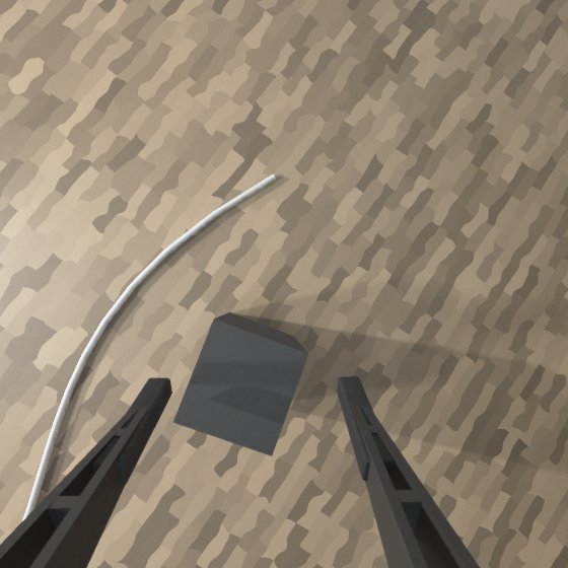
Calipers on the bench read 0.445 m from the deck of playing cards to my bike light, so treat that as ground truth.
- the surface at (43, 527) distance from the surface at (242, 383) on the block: 0.078 m
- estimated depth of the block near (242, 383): 0.134 m
